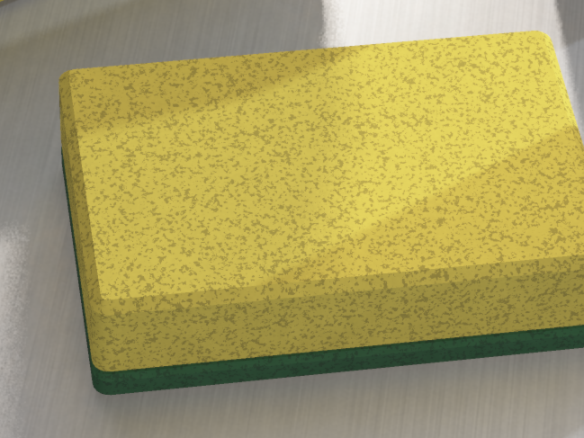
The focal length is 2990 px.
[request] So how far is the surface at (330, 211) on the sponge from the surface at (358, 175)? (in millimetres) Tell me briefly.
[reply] Around 11mm, point to point.
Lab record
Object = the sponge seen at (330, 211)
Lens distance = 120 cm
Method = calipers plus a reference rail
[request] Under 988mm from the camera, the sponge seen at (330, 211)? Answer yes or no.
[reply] No
